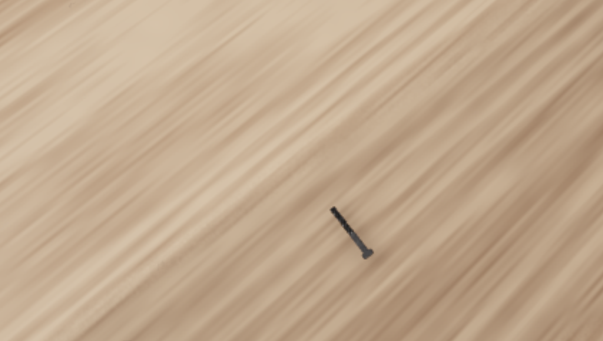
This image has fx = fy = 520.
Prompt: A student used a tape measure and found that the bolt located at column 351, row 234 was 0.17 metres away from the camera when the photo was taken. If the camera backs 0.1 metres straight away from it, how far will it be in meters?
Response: 0.27 metres.

